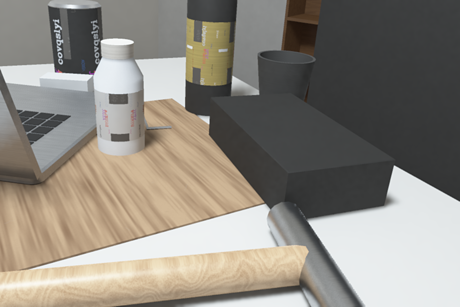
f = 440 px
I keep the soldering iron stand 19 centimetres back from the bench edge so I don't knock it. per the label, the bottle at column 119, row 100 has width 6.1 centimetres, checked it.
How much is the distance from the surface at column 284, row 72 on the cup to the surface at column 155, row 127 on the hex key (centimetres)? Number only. 21.8
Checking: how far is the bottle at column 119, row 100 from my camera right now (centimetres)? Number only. 55
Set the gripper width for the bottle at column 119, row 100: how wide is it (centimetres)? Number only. 6.1
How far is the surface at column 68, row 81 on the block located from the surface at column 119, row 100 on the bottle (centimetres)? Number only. 29.1
